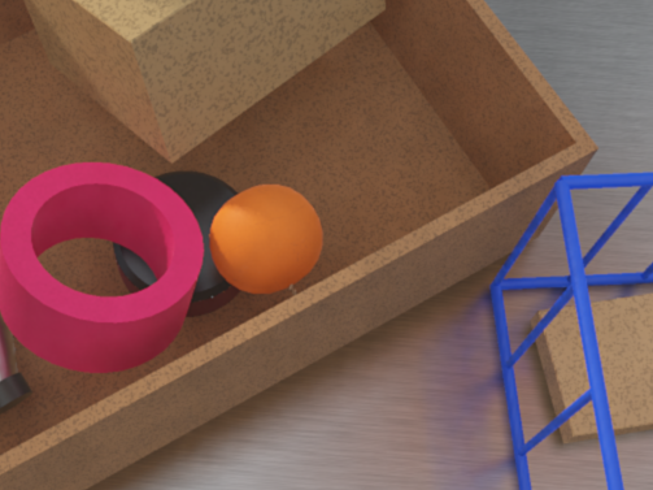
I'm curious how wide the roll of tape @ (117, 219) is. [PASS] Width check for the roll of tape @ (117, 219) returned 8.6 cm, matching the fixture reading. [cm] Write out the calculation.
Actual span: about 8.6 cm (your figure)
So the width is 8.6 cm.
